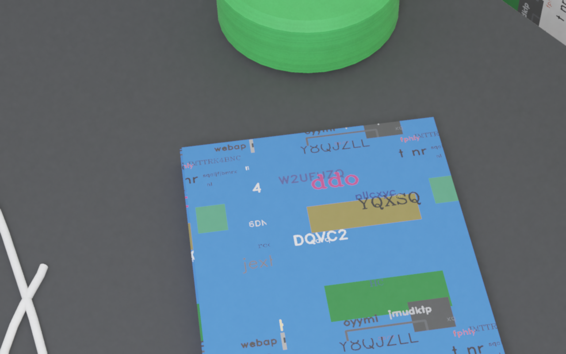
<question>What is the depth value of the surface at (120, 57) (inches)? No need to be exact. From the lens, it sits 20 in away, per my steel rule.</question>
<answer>20 in</answer>
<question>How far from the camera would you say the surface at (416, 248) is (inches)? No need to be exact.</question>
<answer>17 in</answer>
